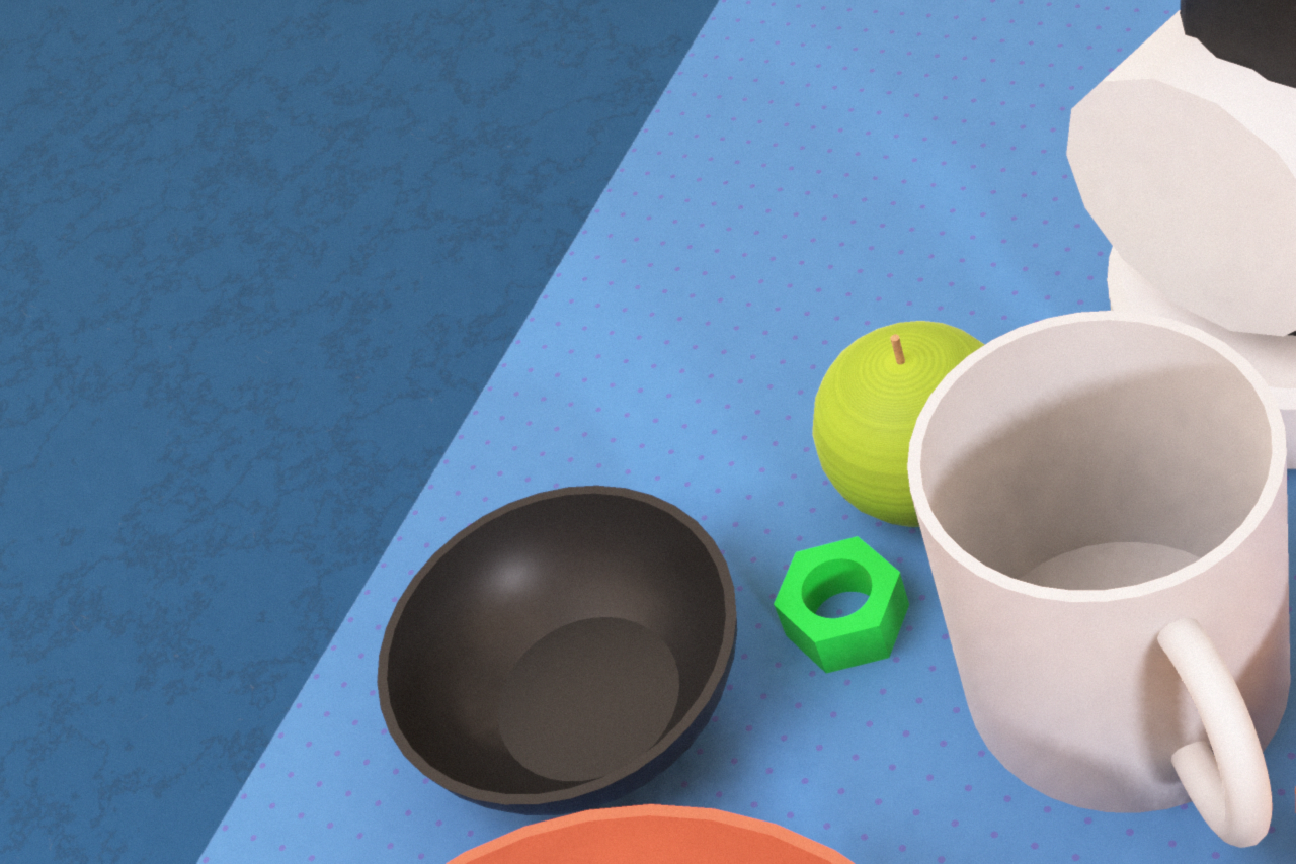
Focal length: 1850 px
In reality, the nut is 3.6 cm wide.
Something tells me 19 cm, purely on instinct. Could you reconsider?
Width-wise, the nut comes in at 3.6 cm.
